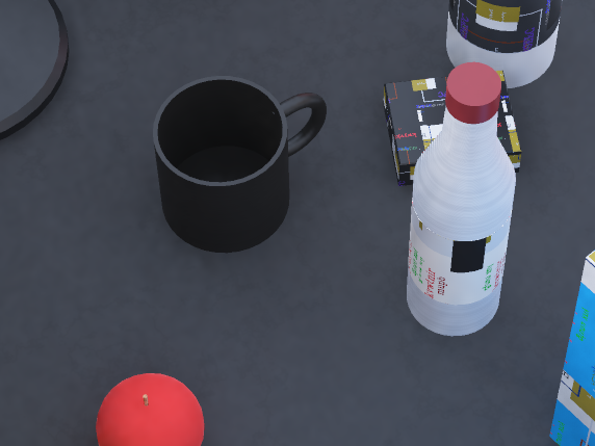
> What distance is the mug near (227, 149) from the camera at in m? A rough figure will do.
1.36m
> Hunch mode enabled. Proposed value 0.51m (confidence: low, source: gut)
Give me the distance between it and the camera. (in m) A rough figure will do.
1.36m
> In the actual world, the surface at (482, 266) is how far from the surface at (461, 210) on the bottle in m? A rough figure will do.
0.07m
